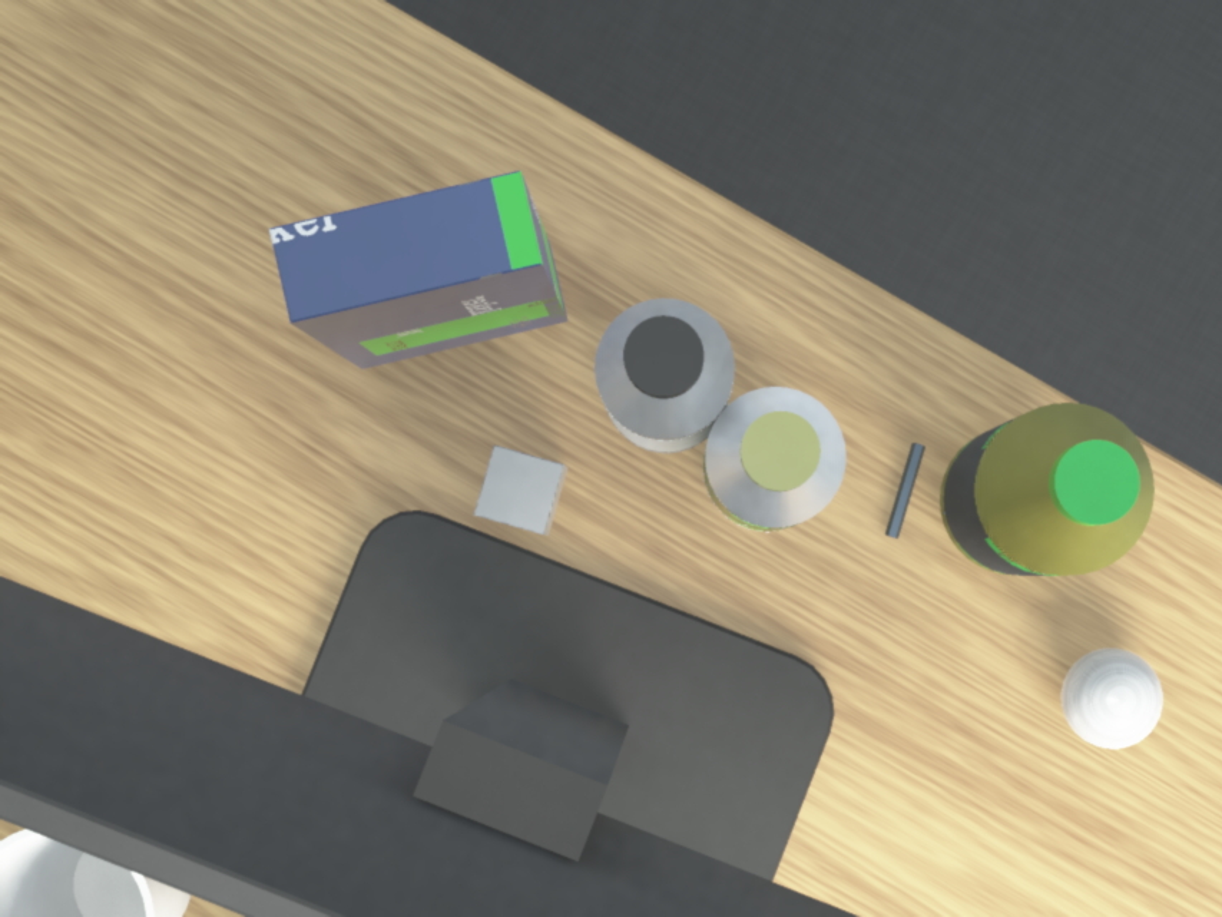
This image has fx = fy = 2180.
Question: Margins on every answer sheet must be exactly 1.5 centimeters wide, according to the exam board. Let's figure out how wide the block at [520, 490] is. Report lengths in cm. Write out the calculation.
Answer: Distance ≈ 93.0 cm
Edges: (485, 480), (558, 501)
Span in the image = sqrt((558 - 485)^2 + (501 - 480)^2) = 76 px
Physical span = distance * span in the image / focal length = 93.0 * 76 / 2180 = 3.2 cm
